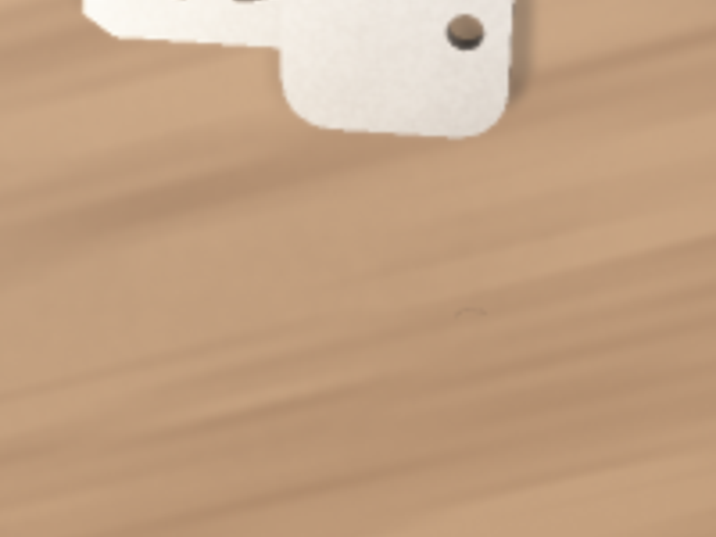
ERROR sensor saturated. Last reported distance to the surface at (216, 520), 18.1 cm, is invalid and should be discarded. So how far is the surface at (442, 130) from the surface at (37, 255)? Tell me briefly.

It's about 4.9 cm.

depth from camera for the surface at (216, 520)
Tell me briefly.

It's 21.7 cm away.

